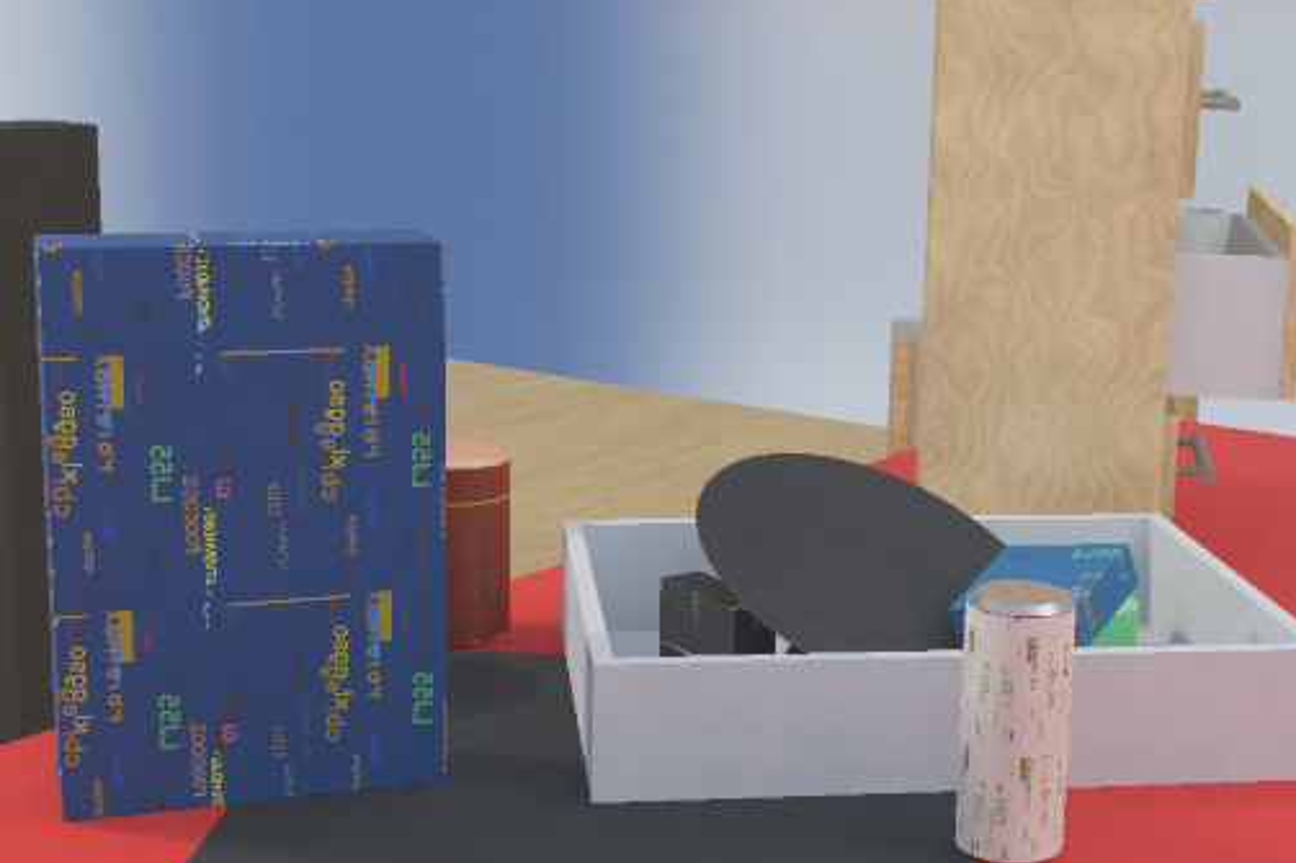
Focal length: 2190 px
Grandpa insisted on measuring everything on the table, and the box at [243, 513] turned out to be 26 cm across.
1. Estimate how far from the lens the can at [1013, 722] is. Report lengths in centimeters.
Around 142 cm
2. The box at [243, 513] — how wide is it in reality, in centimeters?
26 cm
